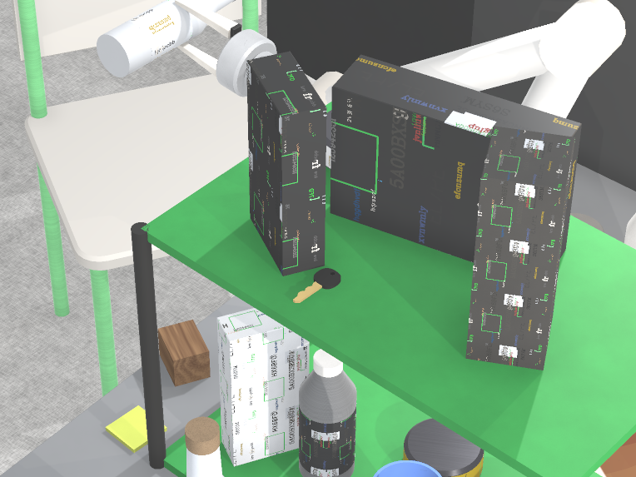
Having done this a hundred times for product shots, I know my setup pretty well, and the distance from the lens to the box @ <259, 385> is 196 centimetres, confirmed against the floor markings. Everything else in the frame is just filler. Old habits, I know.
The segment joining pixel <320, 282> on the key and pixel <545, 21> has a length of 75 centimetres.
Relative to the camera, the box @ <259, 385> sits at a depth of 196 centimetres.
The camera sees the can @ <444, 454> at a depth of 199 centimetres.
